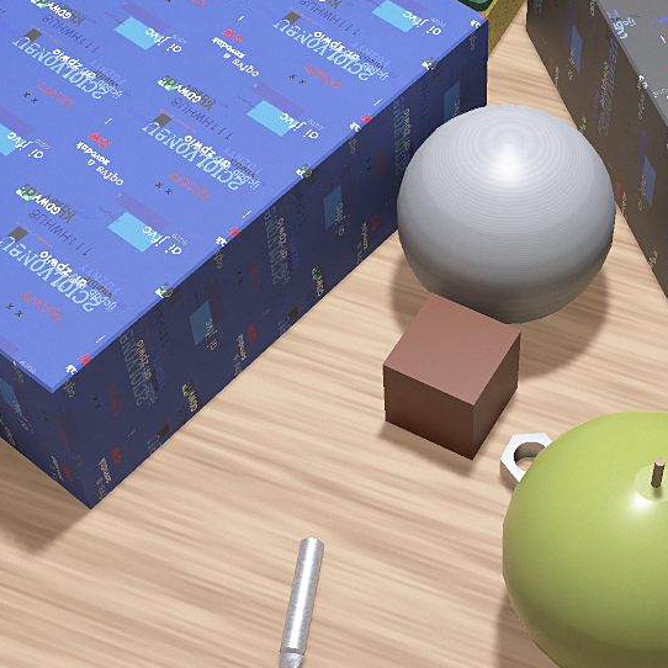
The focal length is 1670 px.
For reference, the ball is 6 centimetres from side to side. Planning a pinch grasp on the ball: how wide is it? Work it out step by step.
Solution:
Actual size = 6.0 cm (as stated)
No estimate is needed, so the answer is 6.0 cm.
